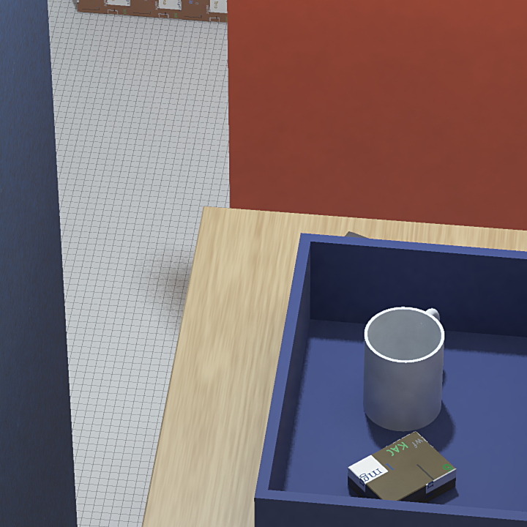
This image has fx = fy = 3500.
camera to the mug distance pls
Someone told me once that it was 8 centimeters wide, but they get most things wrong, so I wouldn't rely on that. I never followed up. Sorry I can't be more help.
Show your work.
True size ≈ 8.3 cm
Opposite edges: (364, 368), (442, 370)
Size in the image = sqrt((442 - 364)^2 + (370 - 368)^2) = 78 px
Depth = focal length * true size / size in the image = 3500 * 8.3 / 78 = 372.4 cm
